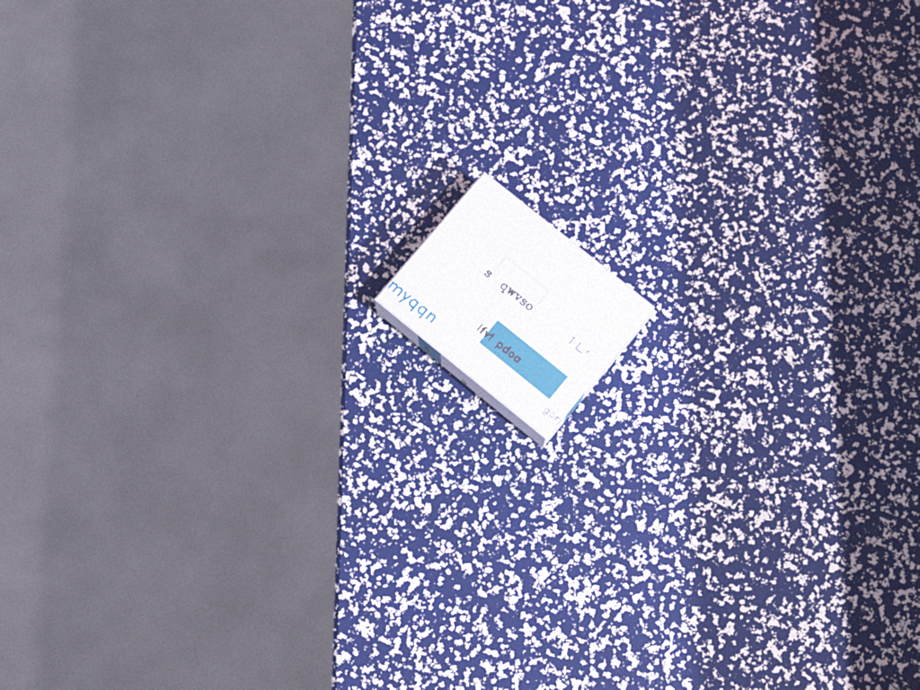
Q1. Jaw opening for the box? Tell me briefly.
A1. roughly 8.9 cm

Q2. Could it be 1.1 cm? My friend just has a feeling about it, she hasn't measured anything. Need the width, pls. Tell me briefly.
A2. My estimate is 8.9 cm.

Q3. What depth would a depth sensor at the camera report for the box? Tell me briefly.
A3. About 67.9 cm from the camera.

